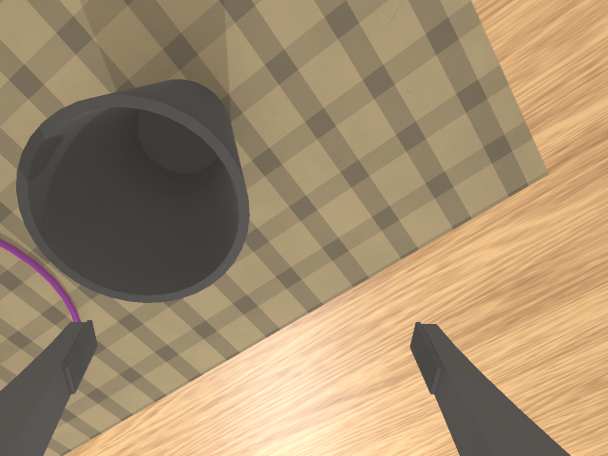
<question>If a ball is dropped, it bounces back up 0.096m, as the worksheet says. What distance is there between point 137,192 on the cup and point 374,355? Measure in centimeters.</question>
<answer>roughly 18.1 cm</answer>
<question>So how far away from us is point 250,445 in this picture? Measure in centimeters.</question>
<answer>Its depth is about 30.5 cm.</answer>
